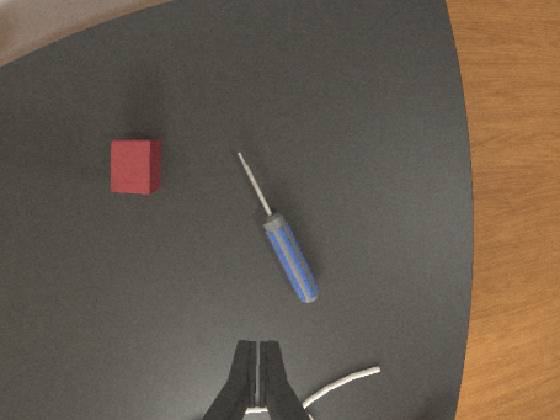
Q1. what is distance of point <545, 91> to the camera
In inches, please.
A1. Approx. 45.5in

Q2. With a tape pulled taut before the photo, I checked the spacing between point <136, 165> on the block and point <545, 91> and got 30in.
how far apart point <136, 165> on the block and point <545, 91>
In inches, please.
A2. 30in

